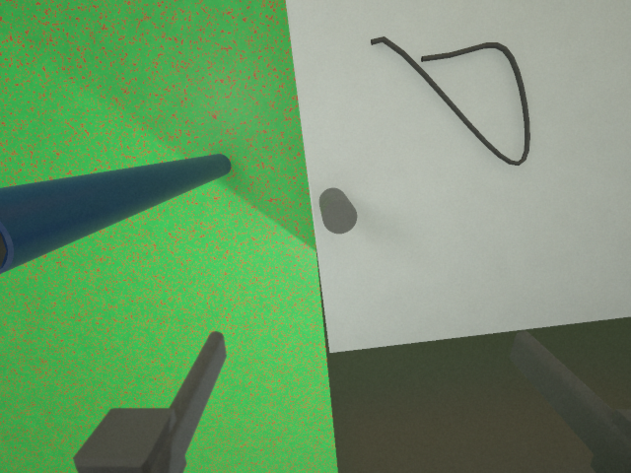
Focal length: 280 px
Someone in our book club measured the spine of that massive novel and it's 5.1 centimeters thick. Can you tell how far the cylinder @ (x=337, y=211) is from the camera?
24.1 centimeters
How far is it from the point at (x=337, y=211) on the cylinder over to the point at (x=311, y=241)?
103.2 centimeters
